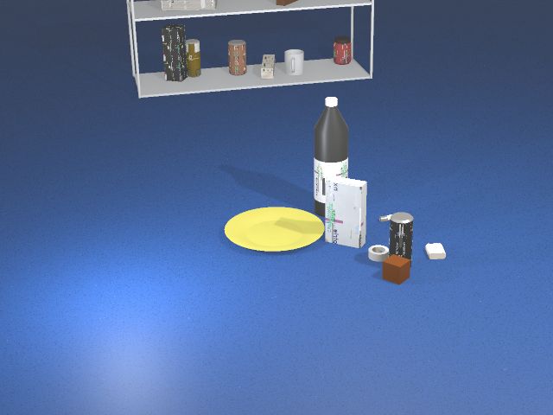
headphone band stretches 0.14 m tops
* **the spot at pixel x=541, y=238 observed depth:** 2.4 m
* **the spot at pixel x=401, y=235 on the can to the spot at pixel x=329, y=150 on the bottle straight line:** 0.4 m
